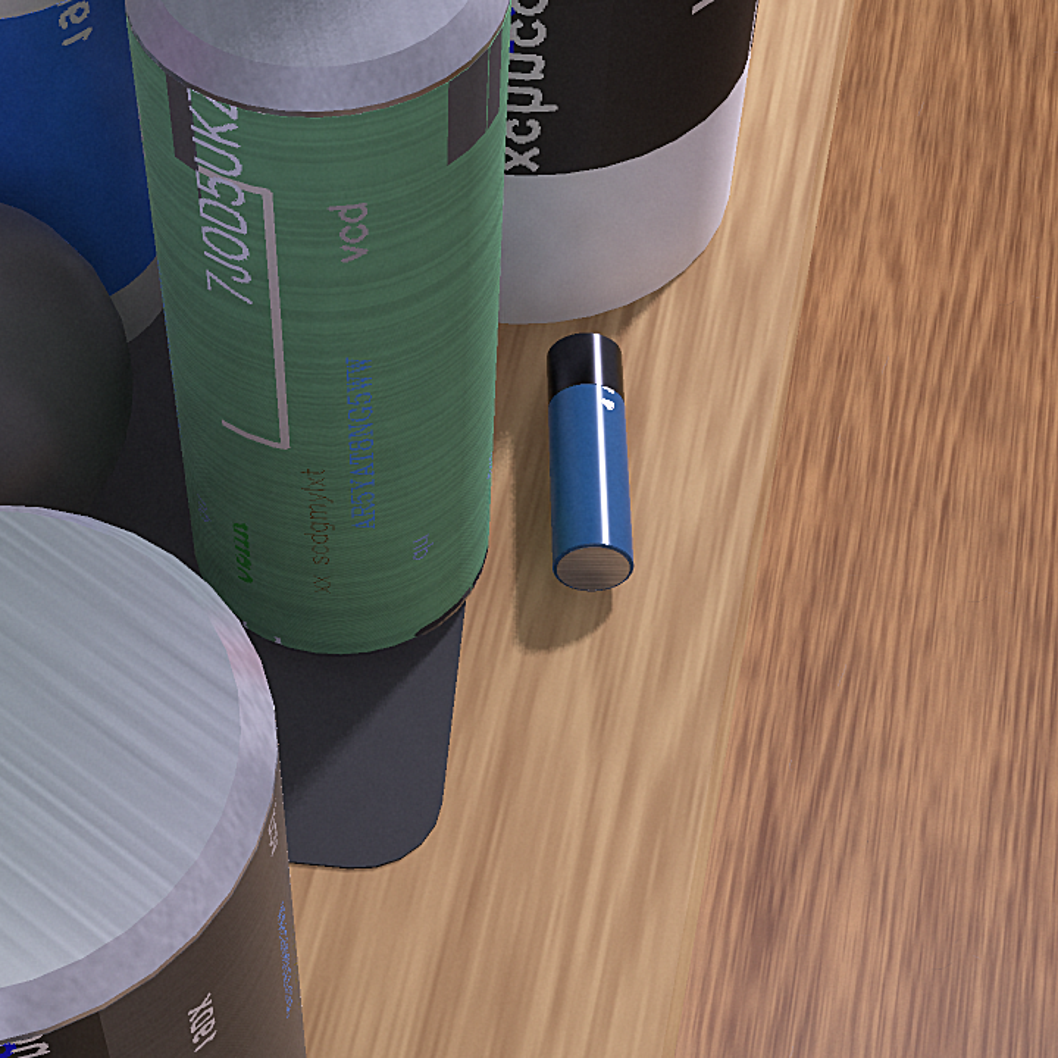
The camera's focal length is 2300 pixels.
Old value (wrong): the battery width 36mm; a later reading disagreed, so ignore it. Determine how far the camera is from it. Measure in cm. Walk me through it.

True size ~ 1.4 cm
Endpoints: (549, 463), (626, 459)
Size in pixels = sqrt((626 - 549)**2 + (463 - 459)**2) = 77 px
Depth = focal length * true size / size in pixels = 2300 * 1.4 / 77 = 41.8 cm
